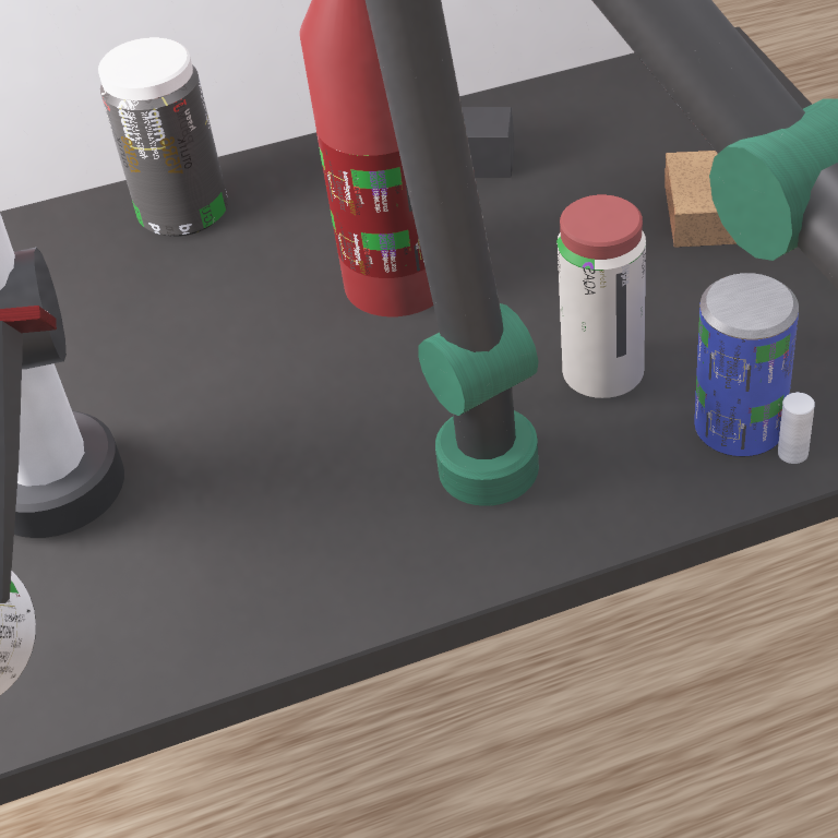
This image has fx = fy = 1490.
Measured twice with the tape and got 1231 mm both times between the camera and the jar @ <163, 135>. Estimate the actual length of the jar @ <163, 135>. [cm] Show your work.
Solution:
Depth = 123.1 cm (given)
Edges: (138, 39), (187, 235)
Apparent span = √((187 - 138)² + (235 - 39)²) = 202 px
Real span = depth · apparent span / focal length = 123.1 · 202 / 1490 = 16.7 cm
